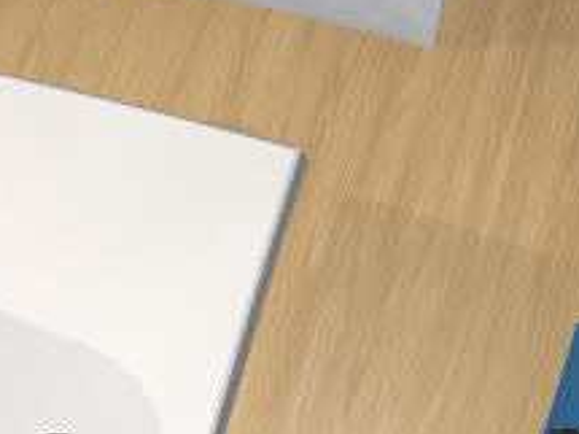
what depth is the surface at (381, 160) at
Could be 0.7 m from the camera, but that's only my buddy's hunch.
0.95 m

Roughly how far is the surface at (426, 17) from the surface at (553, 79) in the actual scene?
0.23 m

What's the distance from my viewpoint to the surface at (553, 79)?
0.932 m

